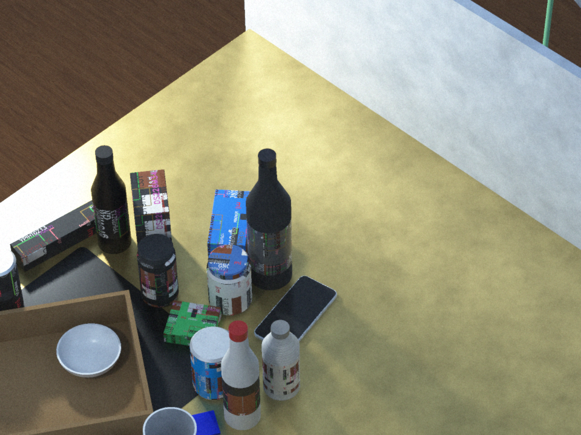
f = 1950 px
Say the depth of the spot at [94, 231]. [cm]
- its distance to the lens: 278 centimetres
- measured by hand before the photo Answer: 278 centimetres
